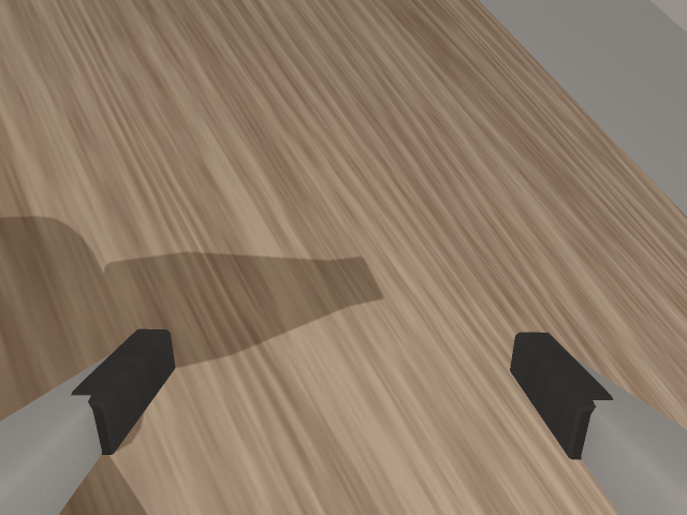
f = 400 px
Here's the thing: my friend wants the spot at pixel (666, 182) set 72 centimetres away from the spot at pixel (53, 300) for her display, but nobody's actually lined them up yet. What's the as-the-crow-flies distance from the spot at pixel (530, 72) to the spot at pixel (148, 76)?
Roughly 25.3 centimetres.

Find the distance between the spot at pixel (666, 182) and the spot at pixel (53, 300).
Roughly 235.5 centimetres.

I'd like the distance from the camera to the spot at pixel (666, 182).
Roughly 182.9 centimetres.

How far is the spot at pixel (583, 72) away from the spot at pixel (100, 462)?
Roughly 266.4 centimetres.

